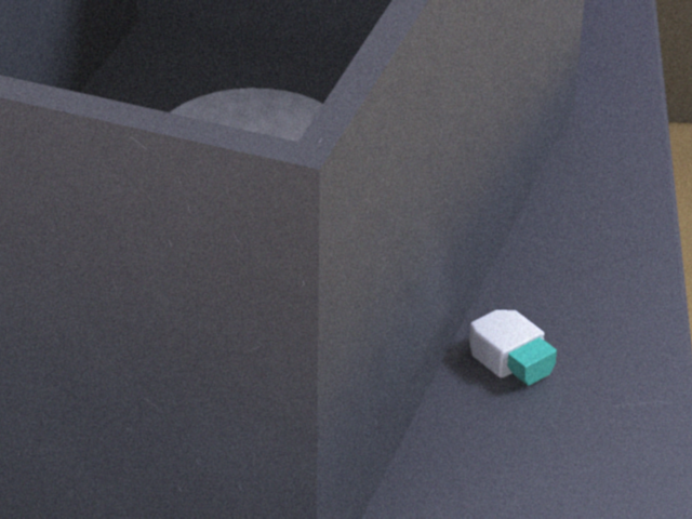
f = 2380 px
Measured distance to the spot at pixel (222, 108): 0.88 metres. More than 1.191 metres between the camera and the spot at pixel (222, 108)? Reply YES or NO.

NO

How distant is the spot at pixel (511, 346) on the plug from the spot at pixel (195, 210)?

0.192 metres

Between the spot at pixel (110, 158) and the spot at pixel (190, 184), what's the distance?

0.024 metres

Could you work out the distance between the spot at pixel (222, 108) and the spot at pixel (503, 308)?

0.129 metres

